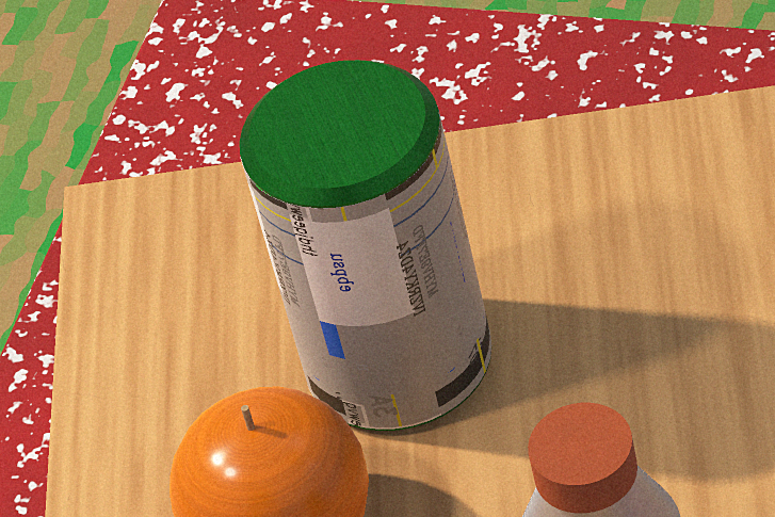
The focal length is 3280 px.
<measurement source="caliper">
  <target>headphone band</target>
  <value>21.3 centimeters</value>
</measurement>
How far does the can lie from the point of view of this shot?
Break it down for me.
Actual size ≈ 13.2 cm
Opposite edges: (319, 65), (424, 423)
Size in the image = √((424 − 319)² + (423 − 65)²) = 373 px
Depth = focal length × actual size ÷ size in the image = 3280 × 13.2 ÷ 373 = 116.1 cm
